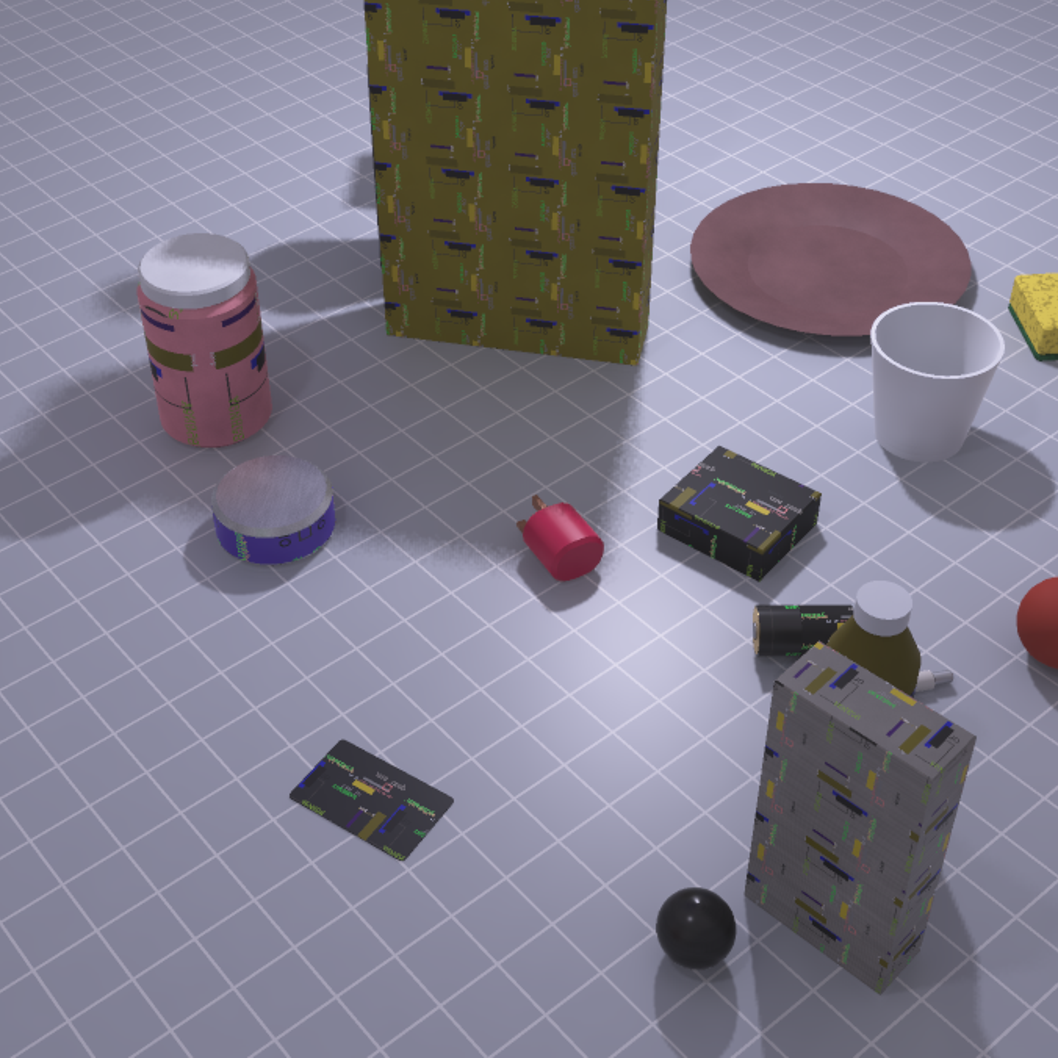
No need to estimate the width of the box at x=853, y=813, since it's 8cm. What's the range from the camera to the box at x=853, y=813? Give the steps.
Real size ≈ 8.0 cm (given)
Edge pixels: (758, 794), (947, 844)
Size in the image = sqrt((947 - 758)^2 + (844 - 794)^2) = 196 px
Focal length ≈ 1670 px
Distance from the camera = focal length * real size / size in the image = 1670 * 8.0 / 196 = 68.2 cm
